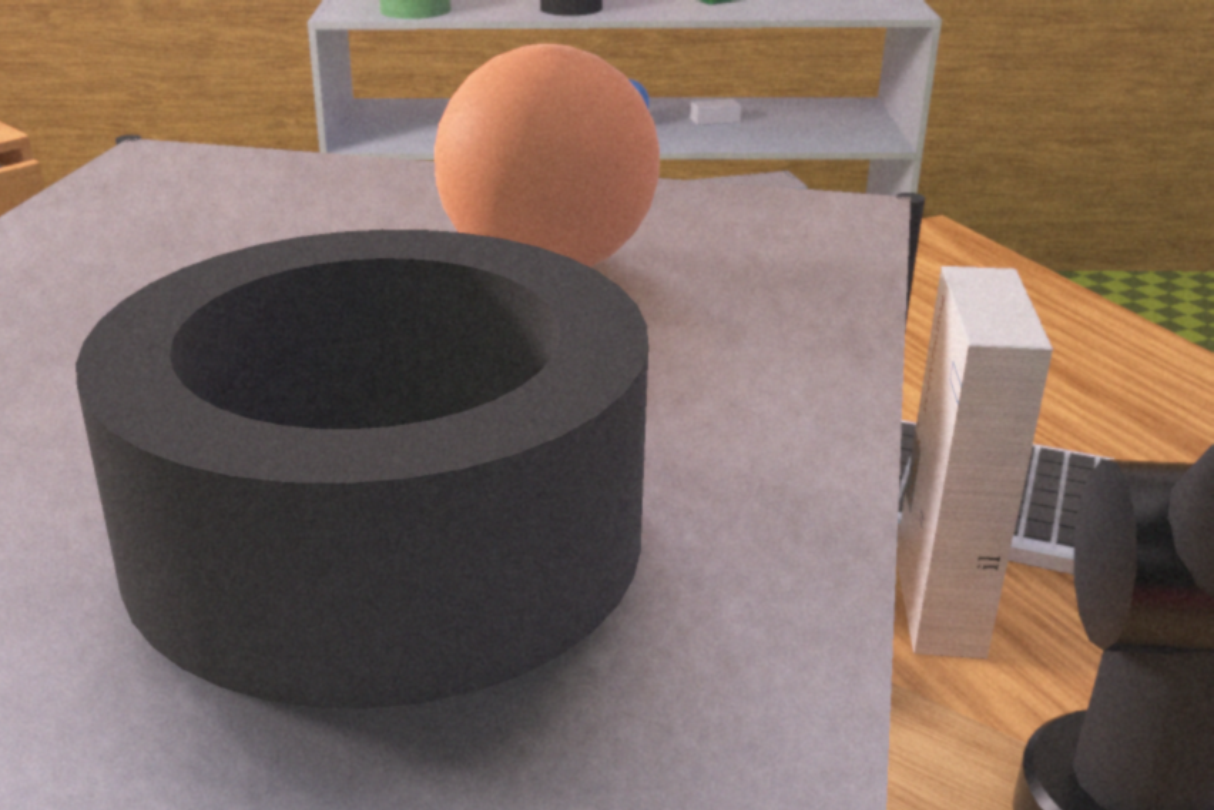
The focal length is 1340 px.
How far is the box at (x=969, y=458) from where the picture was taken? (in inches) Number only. 26.6
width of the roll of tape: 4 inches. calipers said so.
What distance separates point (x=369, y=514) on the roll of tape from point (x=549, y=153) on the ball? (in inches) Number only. 6.7
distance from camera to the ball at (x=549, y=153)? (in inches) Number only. 14.2
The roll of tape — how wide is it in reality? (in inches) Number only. 4
